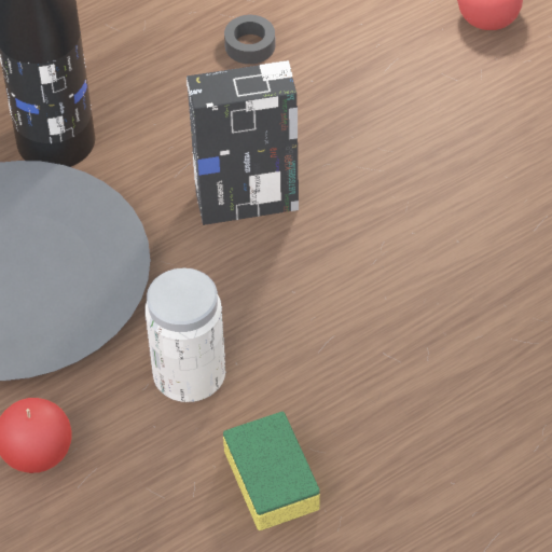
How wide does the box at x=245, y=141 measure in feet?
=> Roughly 0.3 ft.
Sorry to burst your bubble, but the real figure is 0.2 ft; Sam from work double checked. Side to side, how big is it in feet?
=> 0.2 ft, going by the figure you gave.
